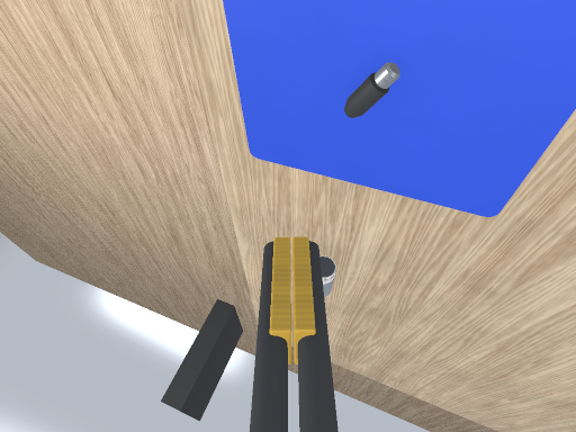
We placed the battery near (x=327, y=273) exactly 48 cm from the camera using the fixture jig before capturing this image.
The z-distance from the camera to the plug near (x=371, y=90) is 25.2 cm.
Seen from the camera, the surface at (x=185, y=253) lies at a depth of 279.9 cm.
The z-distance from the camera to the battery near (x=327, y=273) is 48 cm.
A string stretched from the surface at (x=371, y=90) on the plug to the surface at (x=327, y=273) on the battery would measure 28.6 cm.
